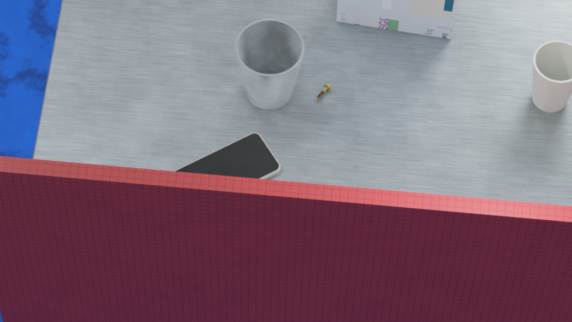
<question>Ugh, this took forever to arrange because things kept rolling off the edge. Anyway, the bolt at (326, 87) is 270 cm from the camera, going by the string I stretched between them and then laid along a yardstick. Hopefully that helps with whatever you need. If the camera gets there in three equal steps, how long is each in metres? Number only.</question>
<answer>0.9</answer>
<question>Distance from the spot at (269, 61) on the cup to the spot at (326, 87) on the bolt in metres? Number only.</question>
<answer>0.09</answer>
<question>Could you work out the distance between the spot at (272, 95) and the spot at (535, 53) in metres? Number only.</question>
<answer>0.37</answer>
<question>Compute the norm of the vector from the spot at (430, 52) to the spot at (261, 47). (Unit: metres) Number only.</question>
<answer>0.25</answer>
